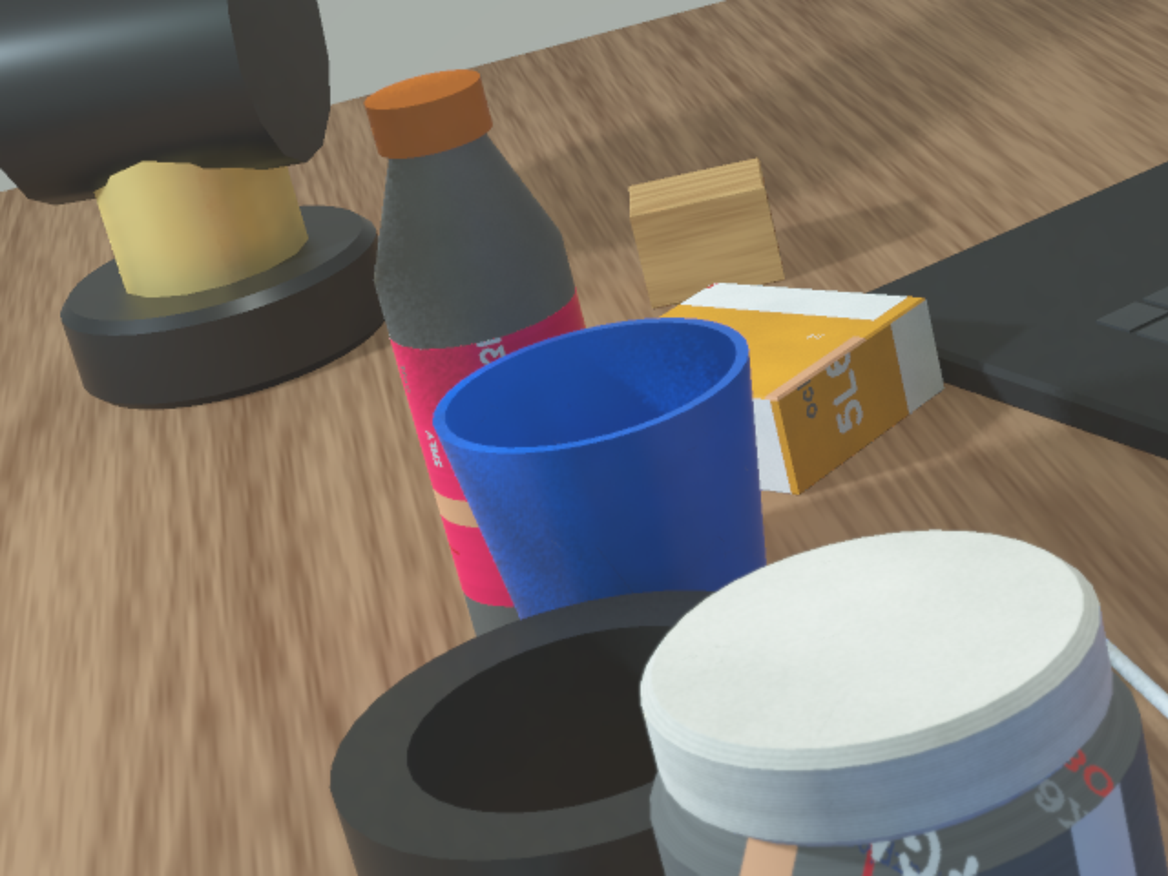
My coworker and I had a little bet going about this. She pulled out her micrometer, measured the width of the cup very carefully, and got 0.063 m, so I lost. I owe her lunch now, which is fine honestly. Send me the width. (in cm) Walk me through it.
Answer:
Actual span = 6.3 cm, as given
Answer: 6.3 cm
